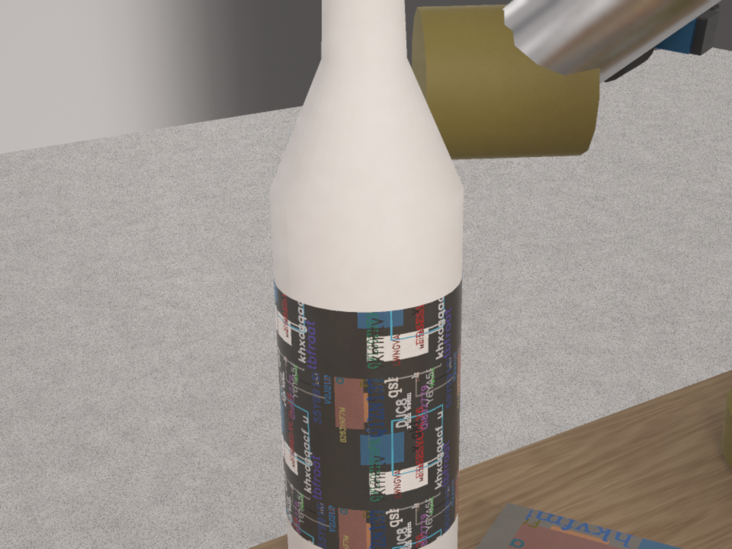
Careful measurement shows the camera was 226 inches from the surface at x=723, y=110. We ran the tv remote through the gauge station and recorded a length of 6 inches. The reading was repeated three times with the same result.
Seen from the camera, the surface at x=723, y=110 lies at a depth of 226 inches.
